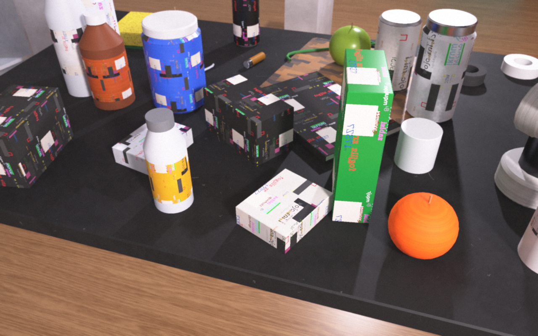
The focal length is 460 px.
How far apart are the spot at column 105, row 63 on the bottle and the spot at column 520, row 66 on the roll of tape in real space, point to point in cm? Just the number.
70.5
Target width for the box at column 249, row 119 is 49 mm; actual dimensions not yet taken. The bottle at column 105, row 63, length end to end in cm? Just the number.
15.3
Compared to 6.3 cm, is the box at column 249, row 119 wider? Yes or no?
yes
